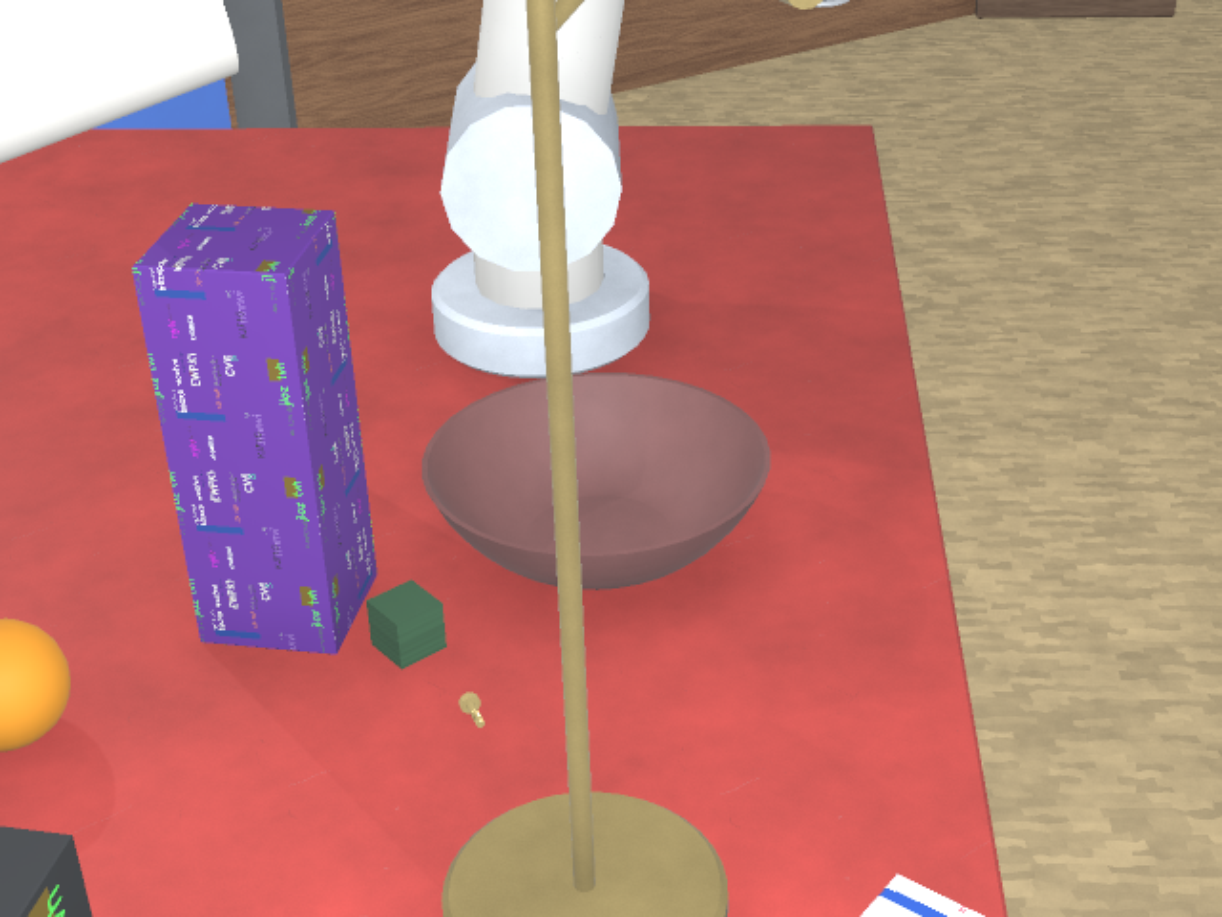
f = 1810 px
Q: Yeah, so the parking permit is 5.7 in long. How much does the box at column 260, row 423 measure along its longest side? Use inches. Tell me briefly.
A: Somewhere around 8.5 in.
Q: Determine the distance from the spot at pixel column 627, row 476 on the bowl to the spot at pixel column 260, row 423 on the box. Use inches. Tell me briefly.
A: About 9.7 in apart.
